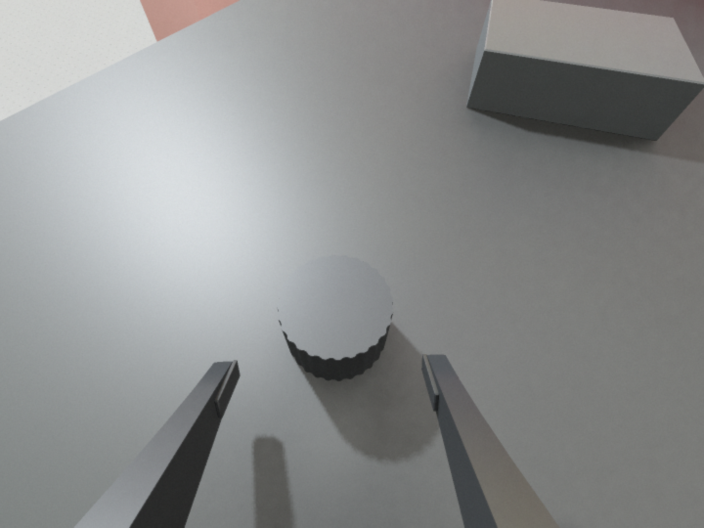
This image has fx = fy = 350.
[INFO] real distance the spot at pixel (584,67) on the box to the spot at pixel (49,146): 0.33 meters
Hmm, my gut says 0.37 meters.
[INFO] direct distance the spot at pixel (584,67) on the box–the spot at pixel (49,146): 0.33 meters
